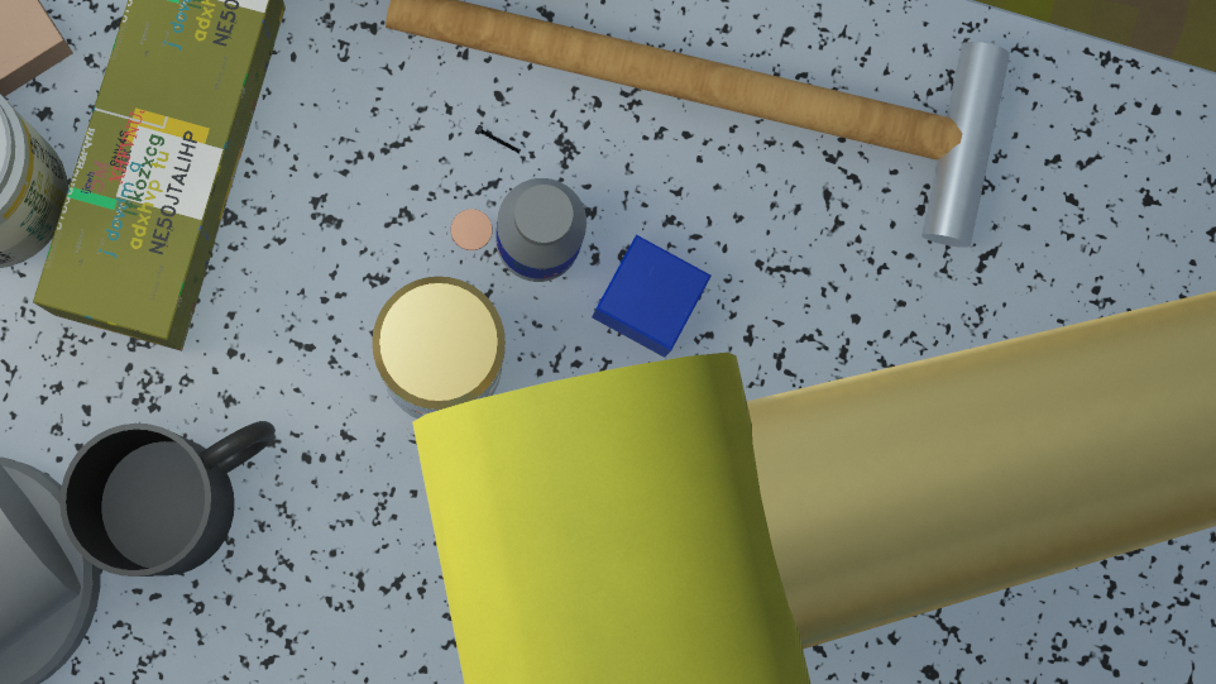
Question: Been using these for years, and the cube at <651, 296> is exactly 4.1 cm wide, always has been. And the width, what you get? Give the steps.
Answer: Physical size ≈ 4.1 cm, as given
So the width is 4.1 cm.
